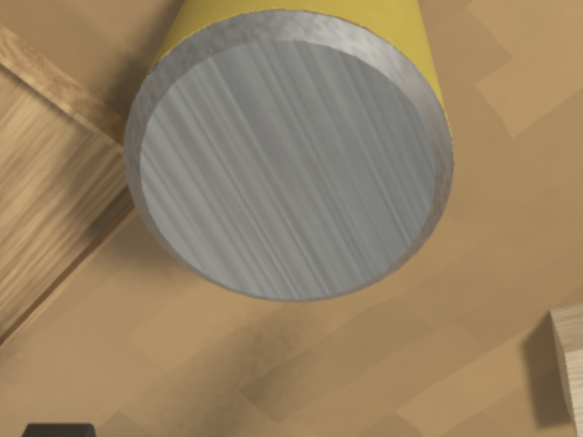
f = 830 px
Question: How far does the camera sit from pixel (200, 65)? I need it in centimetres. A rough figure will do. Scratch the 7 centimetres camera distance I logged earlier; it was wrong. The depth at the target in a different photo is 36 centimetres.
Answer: 15 centimetres

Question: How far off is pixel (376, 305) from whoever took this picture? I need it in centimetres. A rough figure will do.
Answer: 33 centimetres

